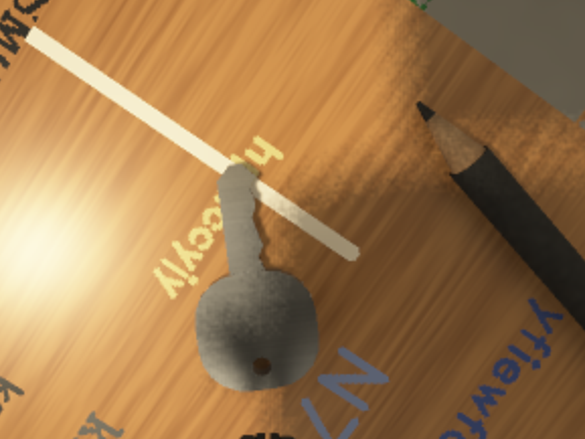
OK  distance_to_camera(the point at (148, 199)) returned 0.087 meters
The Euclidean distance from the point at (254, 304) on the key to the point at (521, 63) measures 0.058 meters.
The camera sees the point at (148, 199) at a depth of 0.087 meters.
